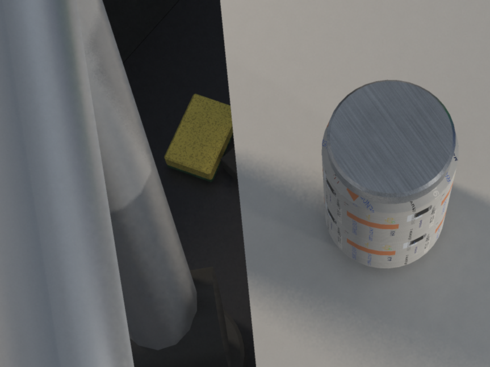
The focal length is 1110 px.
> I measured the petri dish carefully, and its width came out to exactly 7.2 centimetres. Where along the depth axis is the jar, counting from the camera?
68.8 centimetres.
